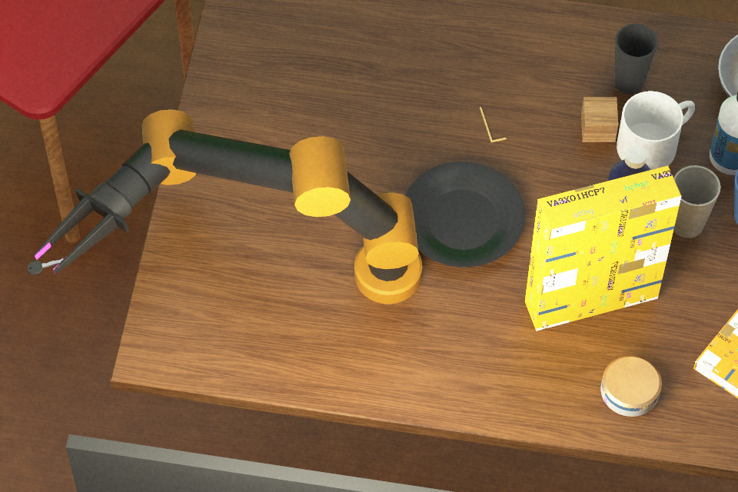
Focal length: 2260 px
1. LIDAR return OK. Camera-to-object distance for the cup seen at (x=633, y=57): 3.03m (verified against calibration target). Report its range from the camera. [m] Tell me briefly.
Depth: 3.03m.
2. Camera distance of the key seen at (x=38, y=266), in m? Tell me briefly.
It's 2.85m away.
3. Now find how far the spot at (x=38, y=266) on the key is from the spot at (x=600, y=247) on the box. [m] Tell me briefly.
Straight line: 0.71m.
